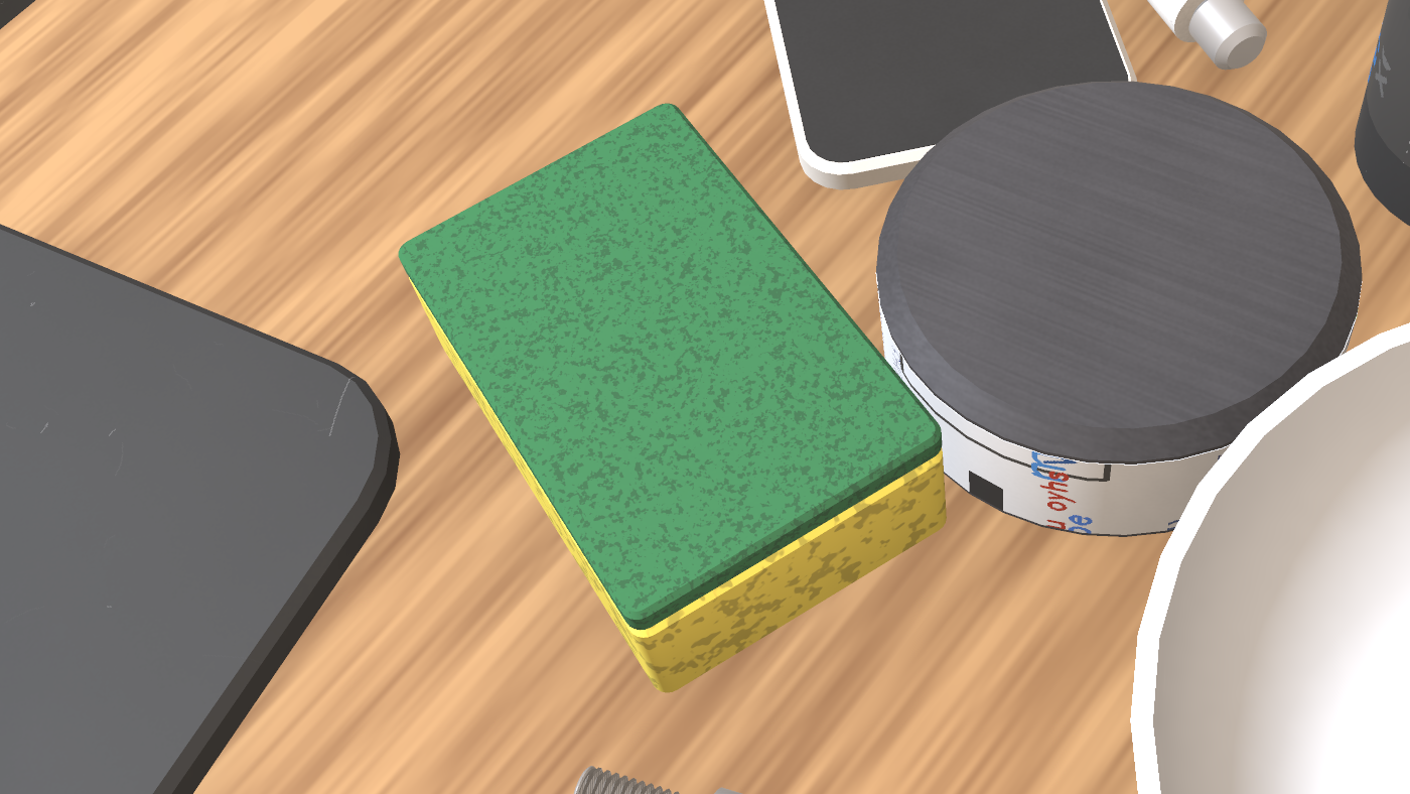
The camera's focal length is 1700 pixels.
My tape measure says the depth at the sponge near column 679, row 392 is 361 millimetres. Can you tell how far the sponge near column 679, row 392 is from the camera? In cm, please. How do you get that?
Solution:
Distance: about 36.1 cm (from the question)
Answer: 36.1 cm
